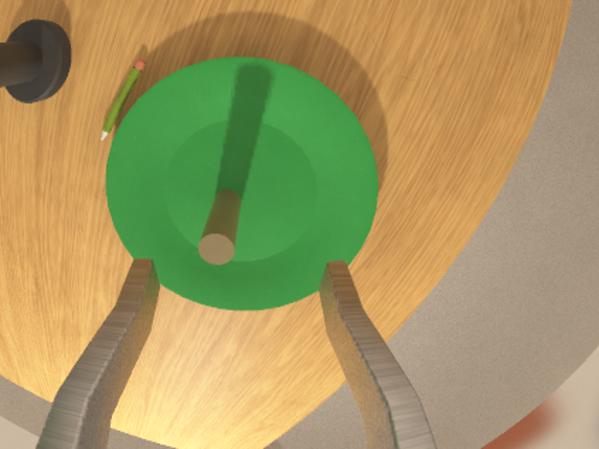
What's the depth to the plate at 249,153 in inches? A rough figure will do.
11
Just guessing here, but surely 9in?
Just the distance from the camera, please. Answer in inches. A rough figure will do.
11
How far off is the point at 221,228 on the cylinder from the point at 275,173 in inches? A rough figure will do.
4
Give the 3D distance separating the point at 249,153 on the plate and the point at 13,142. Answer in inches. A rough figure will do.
11
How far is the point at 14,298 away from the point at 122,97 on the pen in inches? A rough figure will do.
16
